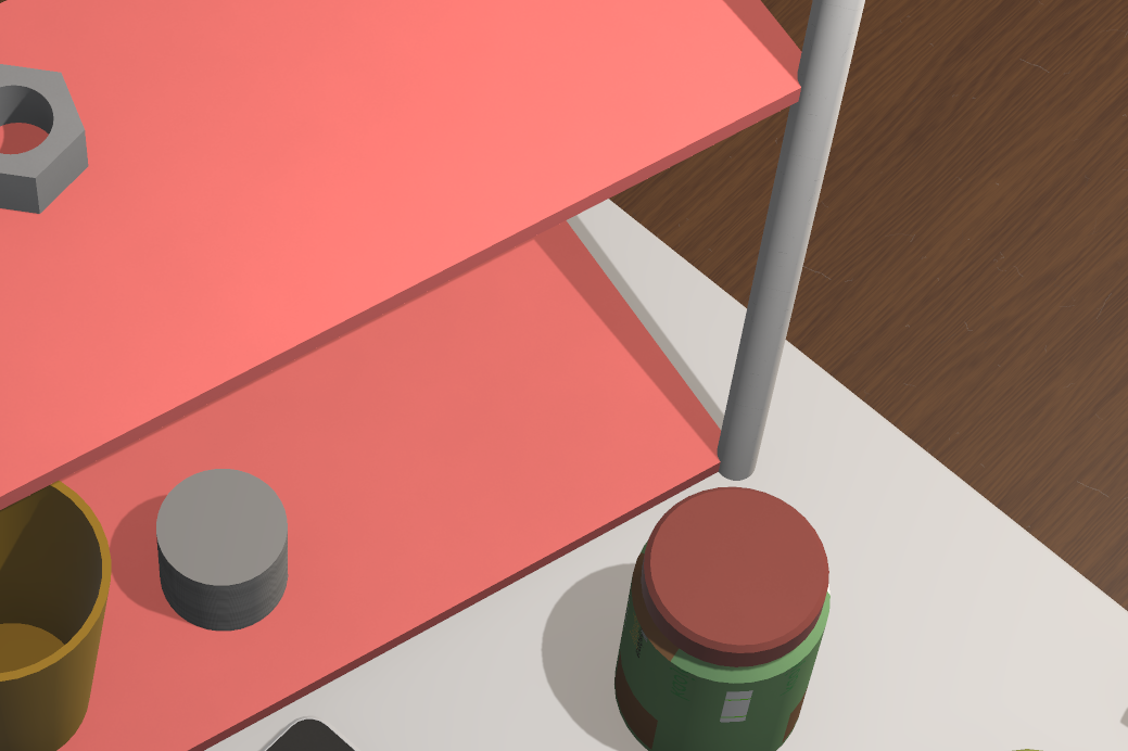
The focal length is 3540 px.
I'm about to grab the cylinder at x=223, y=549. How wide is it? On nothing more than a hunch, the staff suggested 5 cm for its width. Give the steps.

Depth ≈ 124.8 cm
Opposite edges: (157, 550), (287, 550)
Size in the image = 287 - 157 = 130 px
Real size = depth · size in the image / focal length = 124.8 · 130 / 3540 = 4.6 cm
